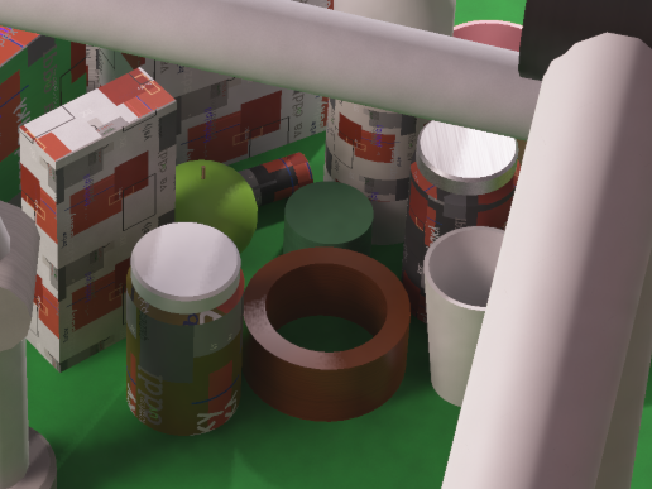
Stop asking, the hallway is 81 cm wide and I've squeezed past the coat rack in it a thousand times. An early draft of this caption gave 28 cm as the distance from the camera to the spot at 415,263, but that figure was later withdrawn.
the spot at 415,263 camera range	216 cm.
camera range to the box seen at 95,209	207 cm.
